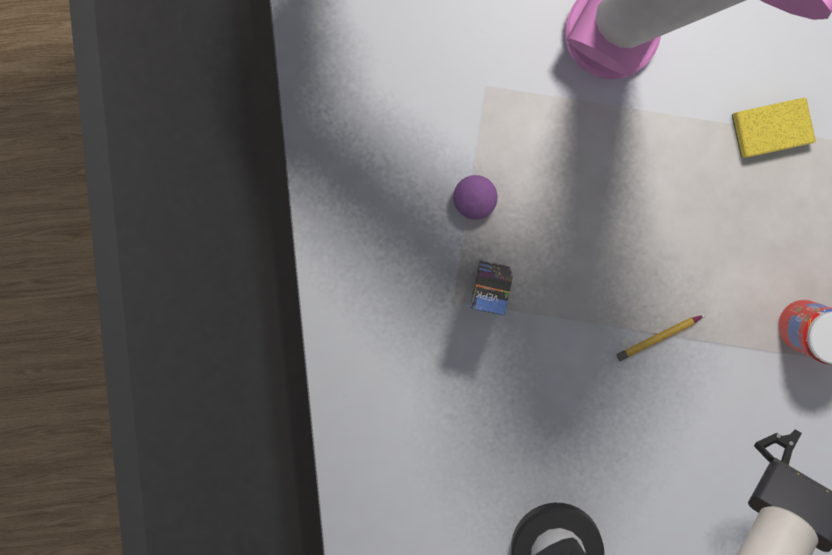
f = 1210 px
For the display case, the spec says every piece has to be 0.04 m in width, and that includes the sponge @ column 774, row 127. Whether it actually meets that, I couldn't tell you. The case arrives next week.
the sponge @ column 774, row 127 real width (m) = 0.06
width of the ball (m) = 0.05
